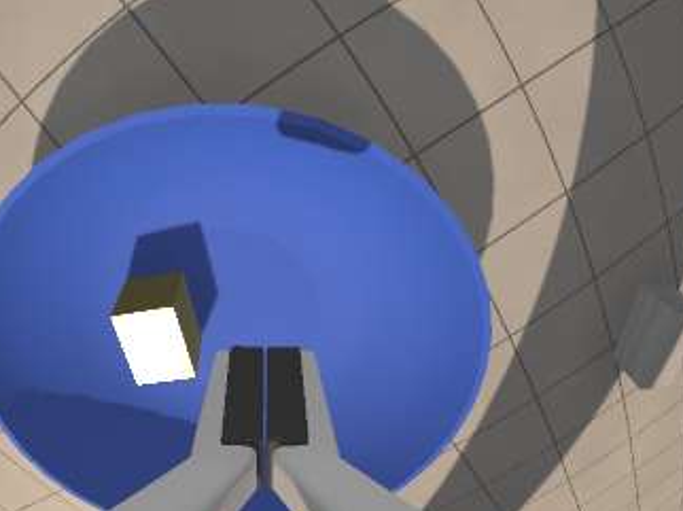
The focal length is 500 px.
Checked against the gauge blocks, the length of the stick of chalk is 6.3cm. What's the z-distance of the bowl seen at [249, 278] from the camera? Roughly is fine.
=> Roughly 19cm.
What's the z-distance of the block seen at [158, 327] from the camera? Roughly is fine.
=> Roughly 16cm.
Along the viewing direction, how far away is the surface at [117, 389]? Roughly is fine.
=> That's 20cm.
